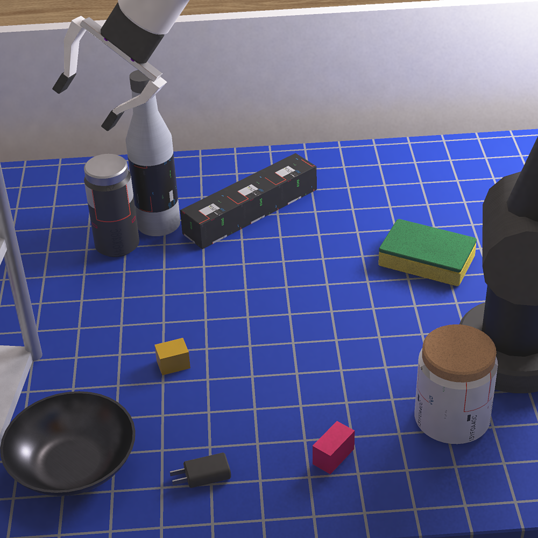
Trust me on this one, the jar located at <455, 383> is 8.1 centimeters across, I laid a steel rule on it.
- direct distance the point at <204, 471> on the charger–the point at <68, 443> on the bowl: 16.3 centimeters.
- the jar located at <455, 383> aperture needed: 8.1 centimeters.
